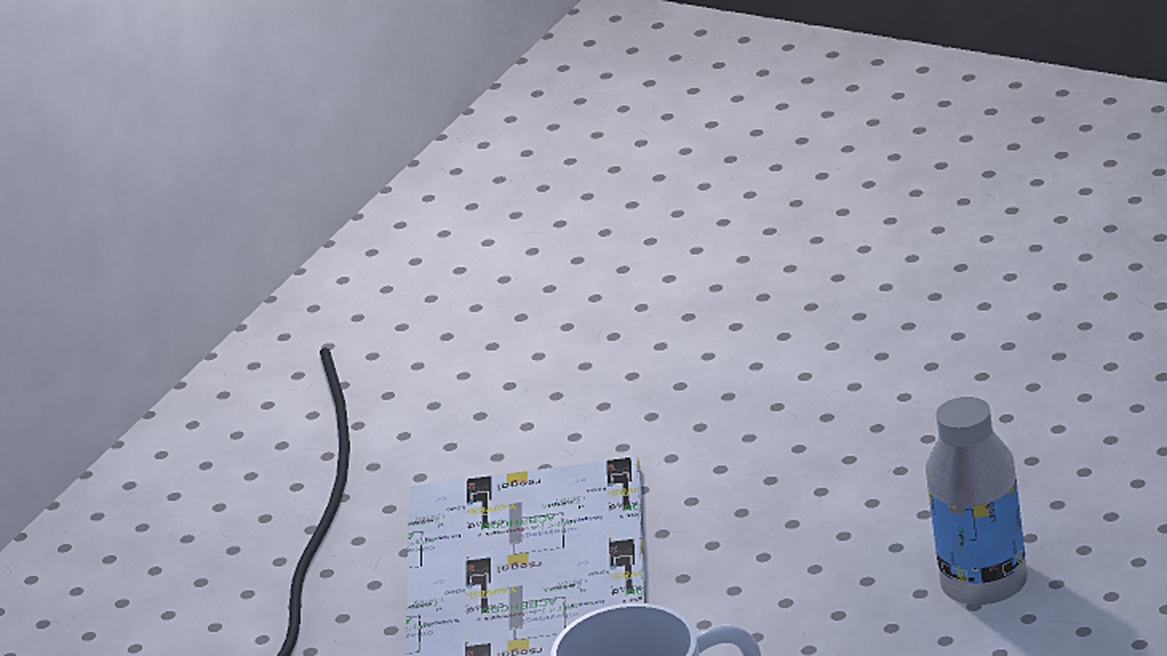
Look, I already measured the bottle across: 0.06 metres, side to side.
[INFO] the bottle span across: 0.06 metres.
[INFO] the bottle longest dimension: 0.15 metres.
